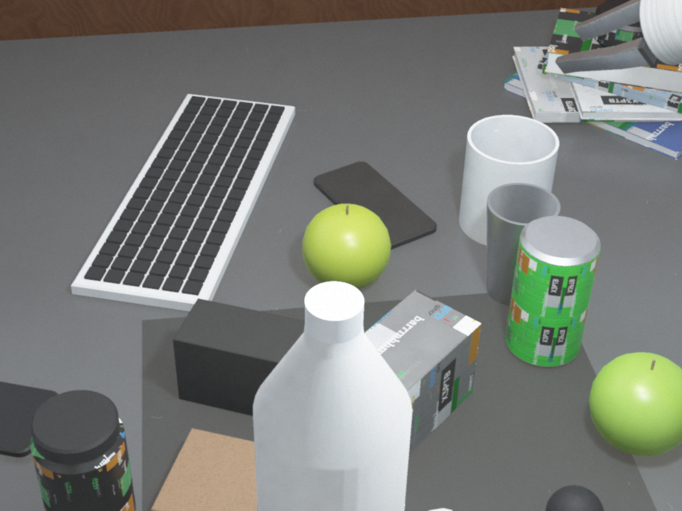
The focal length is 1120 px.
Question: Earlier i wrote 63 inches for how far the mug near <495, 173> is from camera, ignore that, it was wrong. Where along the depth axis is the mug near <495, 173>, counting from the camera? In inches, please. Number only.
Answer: 41.7

